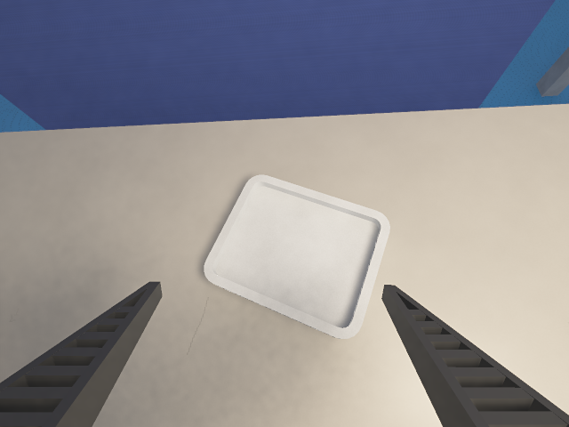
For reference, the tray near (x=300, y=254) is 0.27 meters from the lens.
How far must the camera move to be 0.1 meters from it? 0.17 meters.
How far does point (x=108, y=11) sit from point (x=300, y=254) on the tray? Around 0.766 meters.
